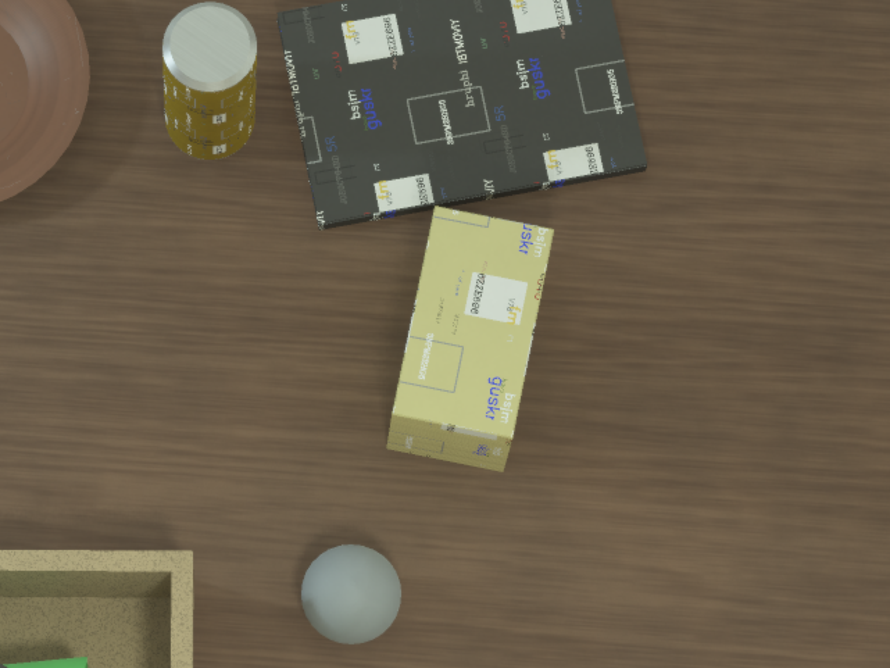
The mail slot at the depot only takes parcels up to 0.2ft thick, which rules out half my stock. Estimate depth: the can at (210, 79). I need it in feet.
7.9
